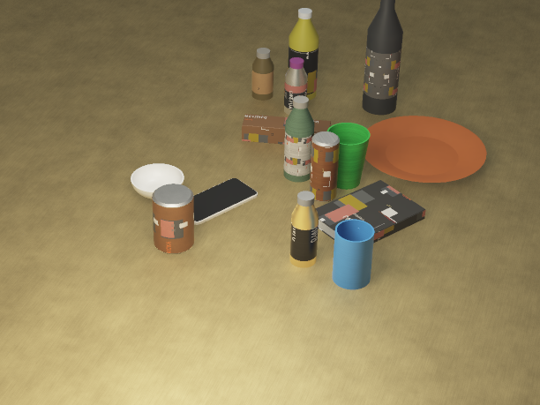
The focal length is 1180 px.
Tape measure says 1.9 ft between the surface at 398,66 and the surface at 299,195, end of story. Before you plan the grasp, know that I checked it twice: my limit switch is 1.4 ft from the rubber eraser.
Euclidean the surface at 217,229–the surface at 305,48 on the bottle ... 1.7 ft
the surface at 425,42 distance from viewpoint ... 9.2 ft
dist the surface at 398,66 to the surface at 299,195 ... 1.9 ft
